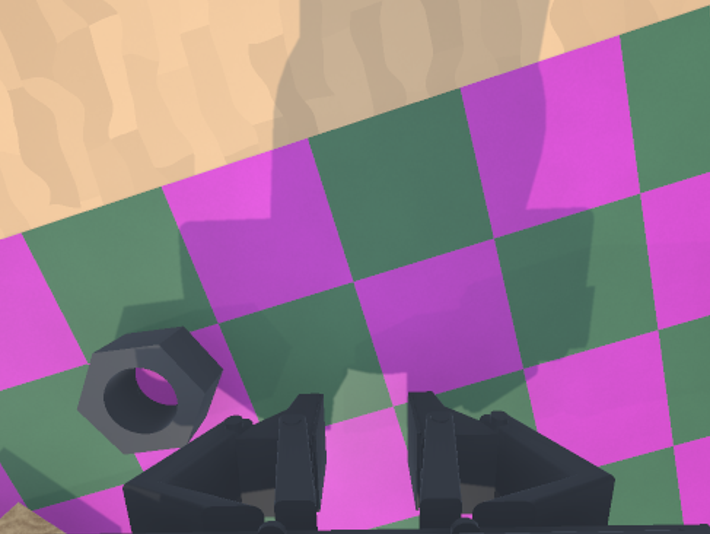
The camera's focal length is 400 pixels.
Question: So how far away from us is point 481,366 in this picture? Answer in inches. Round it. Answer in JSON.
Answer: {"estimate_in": 5}

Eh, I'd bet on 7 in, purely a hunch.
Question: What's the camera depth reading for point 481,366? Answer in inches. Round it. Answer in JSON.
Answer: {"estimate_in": 5}

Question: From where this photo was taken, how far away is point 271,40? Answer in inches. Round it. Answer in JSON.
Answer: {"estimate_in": 4}

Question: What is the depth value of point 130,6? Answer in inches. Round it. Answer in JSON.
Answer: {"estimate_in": 4}

